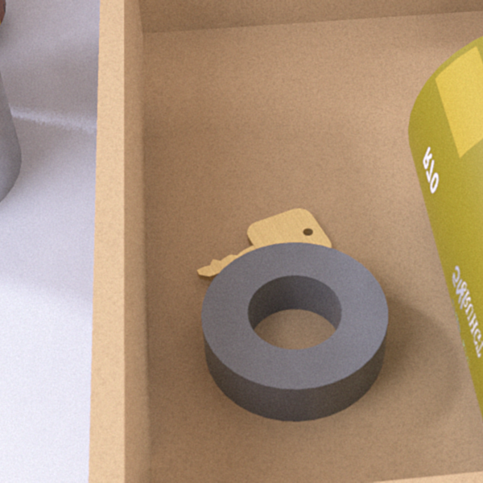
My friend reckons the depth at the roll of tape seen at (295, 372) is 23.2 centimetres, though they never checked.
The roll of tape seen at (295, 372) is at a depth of 34.1 centimetres.
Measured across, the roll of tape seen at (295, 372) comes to 6.1 centimetres.
